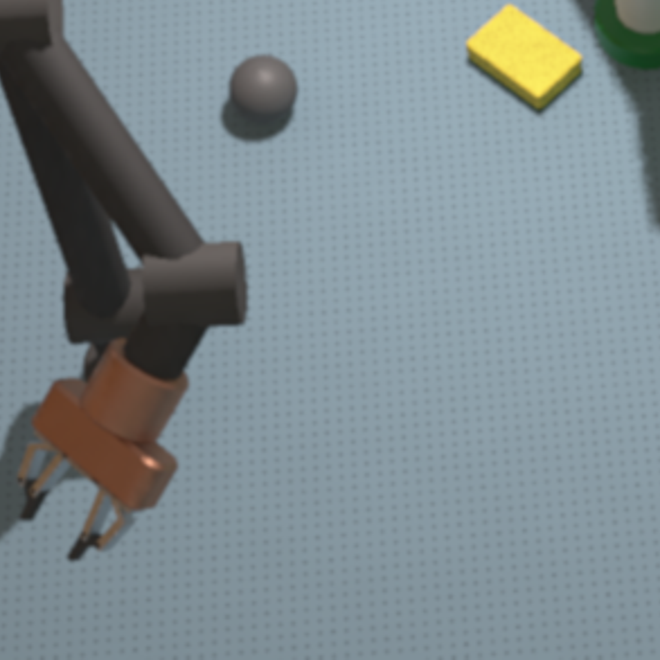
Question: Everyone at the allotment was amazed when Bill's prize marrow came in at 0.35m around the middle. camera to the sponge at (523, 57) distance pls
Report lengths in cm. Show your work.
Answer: Physical span ~ 10.4 cm
Endpoints: (483, 27), (566, 89)
Span in the image = sqrt((566 - 483)**2 + (89 - 27)**2) = 104 px
Focal length ~ 2990 px
Depth = focal length * physical span / span in the image = 2990 * 10.4 / 104 = 299.0 cm
